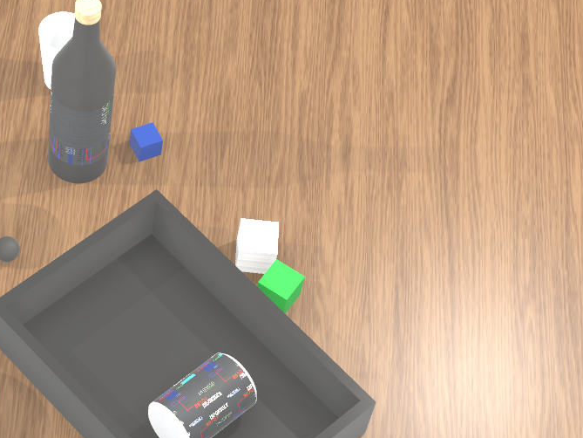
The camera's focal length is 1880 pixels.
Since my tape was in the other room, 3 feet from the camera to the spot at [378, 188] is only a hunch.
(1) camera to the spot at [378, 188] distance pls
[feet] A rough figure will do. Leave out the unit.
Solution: 8
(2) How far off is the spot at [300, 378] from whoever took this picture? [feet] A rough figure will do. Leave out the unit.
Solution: 7
